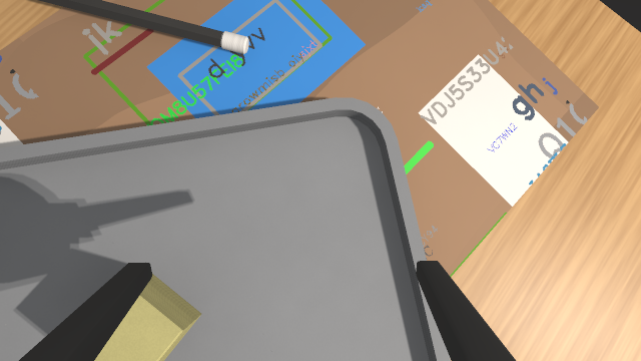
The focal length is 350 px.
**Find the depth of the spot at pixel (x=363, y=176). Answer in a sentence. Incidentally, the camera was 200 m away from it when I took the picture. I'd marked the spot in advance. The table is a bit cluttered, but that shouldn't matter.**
I think there's been a mix-up: it looks like 199 mm, not 200 m.

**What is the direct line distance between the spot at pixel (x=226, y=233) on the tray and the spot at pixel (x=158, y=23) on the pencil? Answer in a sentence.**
It comes to 122 mm.

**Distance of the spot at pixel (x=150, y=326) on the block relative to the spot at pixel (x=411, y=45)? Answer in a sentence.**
It comes to 205 mm.

